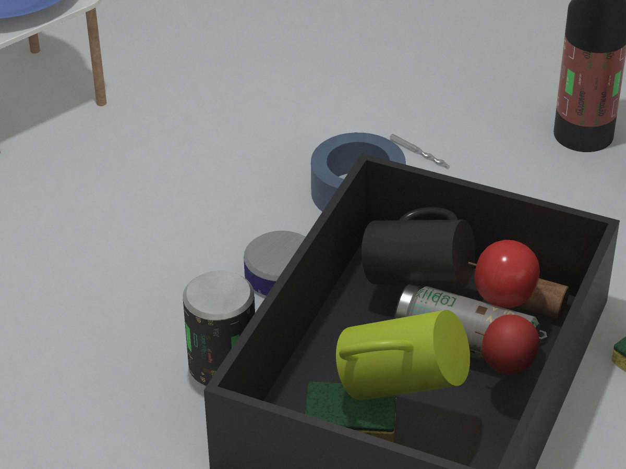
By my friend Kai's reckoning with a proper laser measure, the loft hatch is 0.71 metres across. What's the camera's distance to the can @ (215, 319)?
around 1.61 metres
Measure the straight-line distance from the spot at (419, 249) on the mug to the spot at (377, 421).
around 0.2 metres
